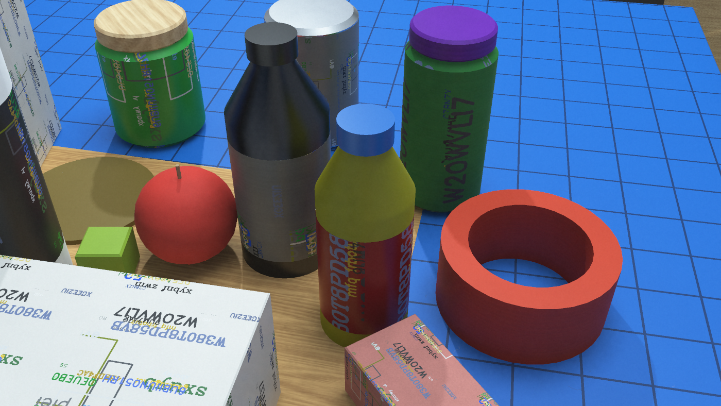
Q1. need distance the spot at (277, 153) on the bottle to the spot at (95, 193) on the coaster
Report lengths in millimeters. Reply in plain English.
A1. 202 millimetres

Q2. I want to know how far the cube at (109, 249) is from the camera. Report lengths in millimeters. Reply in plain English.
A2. Looks like 466 millimetres.

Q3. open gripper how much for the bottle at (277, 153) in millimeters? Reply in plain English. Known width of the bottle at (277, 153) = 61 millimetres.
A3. 61 millimetres

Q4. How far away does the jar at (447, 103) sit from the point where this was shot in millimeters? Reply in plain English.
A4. It's 475 millimetres away.

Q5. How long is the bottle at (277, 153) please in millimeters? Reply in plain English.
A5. 167 millimetres.

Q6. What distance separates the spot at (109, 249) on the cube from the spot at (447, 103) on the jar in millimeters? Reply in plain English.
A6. It comes to 238 millimetres.

